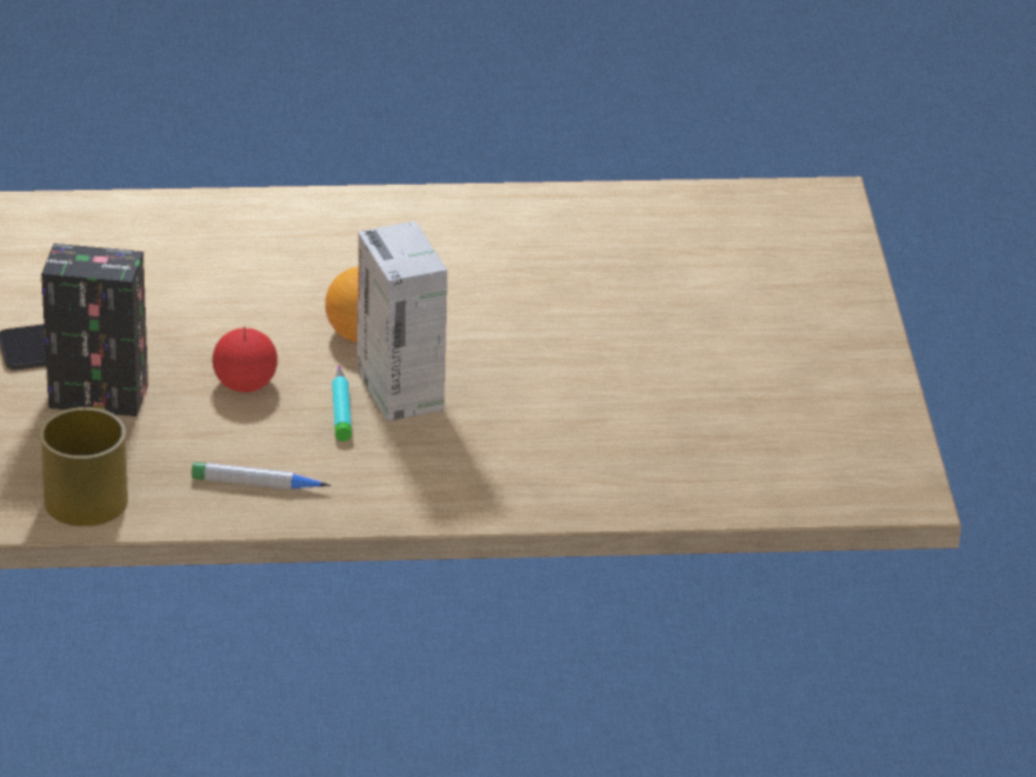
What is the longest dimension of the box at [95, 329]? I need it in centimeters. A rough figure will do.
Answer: about 16 cm
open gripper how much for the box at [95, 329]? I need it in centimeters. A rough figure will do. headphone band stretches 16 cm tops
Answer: about 10 cm
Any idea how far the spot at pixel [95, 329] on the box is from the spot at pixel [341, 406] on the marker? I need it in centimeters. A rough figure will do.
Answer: about 26 cm
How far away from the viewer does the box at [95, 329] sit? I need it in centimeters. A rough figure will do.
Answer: about 358 cm
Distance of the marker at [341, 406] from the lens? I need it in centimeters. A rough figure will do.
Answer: about 363 cm
